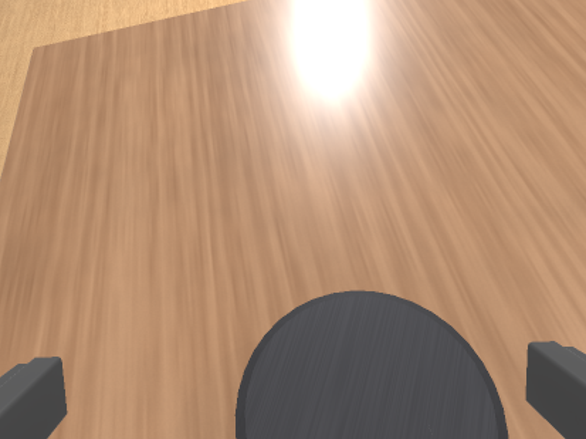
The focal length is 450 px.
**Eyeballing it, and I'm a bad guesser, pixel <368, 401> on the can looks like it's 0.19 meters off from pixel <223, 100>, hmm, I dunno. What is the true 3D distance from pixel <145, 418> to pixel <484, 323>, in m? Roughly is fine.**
0.14 meters

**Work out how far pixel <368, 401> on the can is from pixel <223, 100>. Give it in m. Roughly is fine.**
0.21 meters

